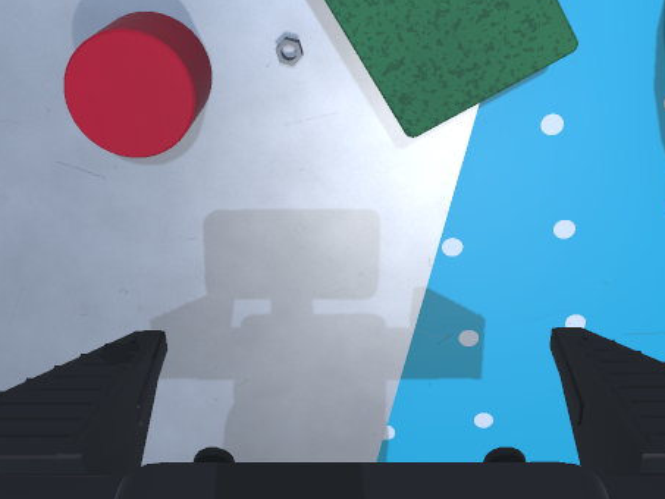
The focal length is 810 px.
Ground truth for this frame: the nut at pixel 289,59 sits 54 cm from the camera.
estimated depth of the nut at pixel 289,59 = 54 cm.
